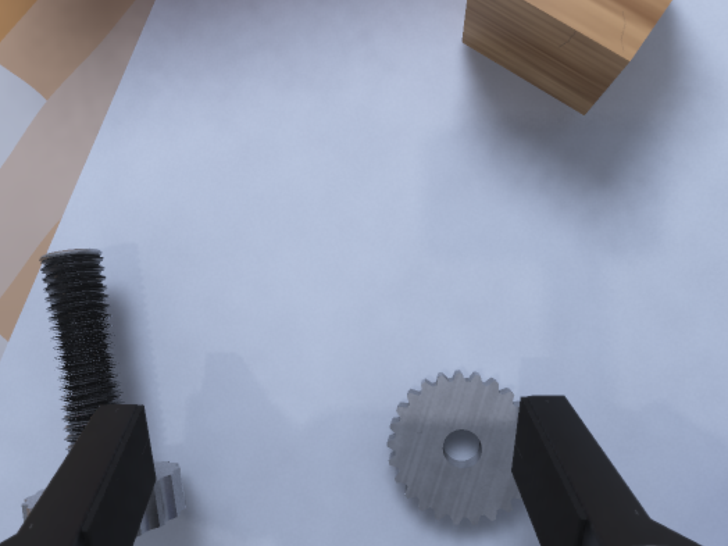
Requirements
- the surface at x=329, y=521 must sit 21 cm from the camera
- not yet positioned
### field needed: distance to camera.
17.1 cm

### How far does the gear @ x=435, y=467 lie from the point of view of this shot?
16.1 cm

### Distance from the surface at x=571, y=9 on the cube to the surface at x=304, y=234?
8.5 cm

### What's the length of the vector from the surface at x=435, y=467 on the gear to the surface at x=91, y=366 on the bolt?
9.1 cm

